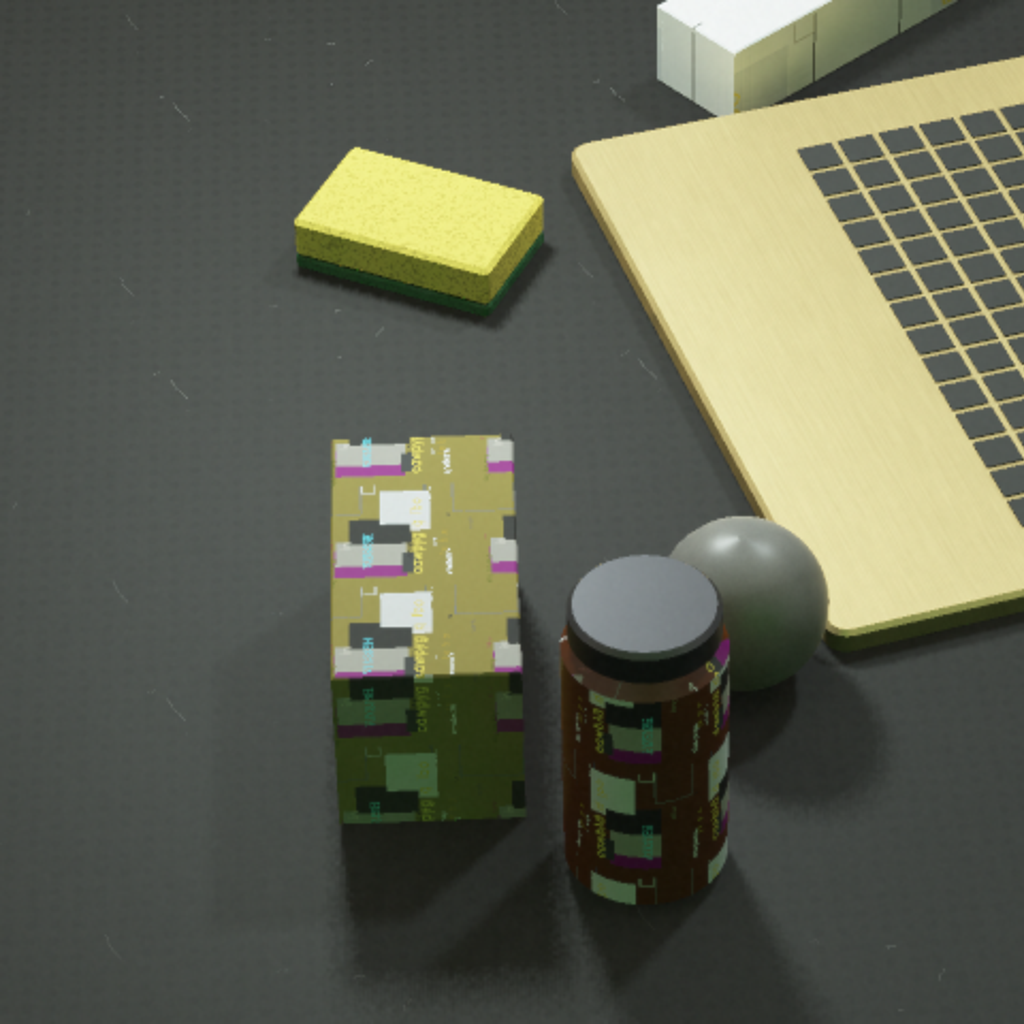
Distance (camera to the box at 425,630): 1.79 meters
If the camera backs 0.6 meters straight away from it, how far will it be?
Going by the figure you gave, it's 2.39 meters.

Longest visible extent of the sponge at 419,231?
The overall length of the sponge at 419,231 works out to 0.09 meters.

